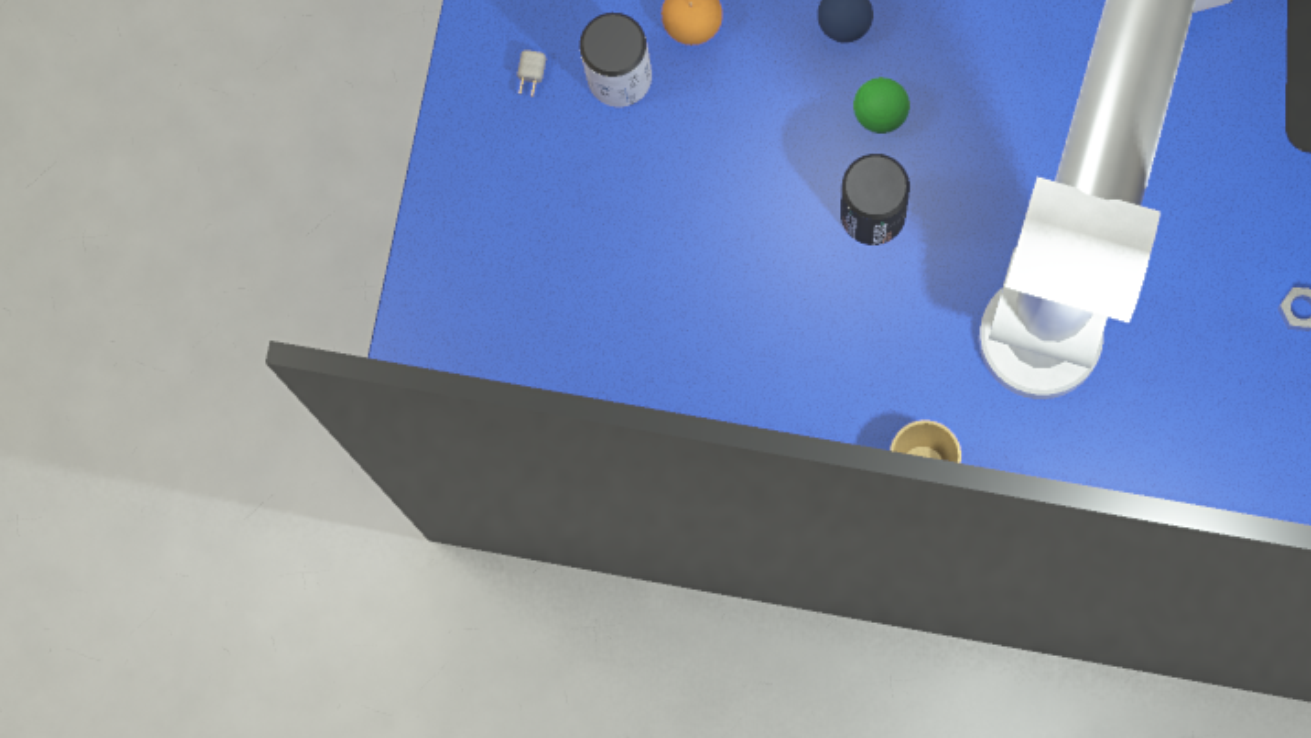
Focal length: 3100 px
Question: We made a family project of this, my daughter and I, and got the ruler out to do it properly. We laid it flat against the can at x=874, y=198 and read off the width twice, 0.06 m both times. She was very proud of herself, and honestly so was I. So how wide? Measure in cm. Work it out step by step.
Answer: Physical size = 6.0 cm (your figure)
There's nothing to calculate: the width is 6.0 cm.
